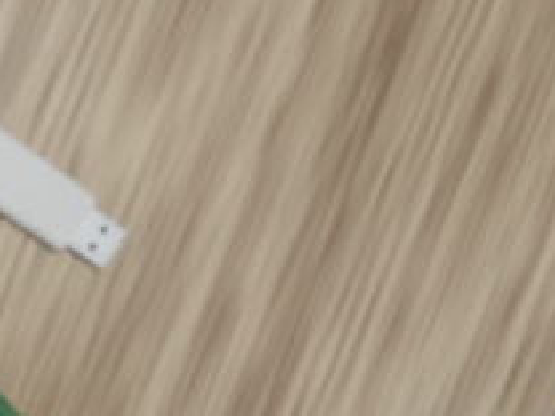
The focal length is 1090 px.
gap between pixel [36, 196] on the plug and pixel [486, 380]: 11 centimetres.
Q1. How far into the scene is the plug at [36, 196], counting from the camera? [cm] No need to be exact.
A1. 20 centimetres from the camera.

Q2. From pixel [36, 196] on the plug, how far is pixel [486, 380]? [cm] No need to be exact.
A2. From what you told me, 11 centimetres.

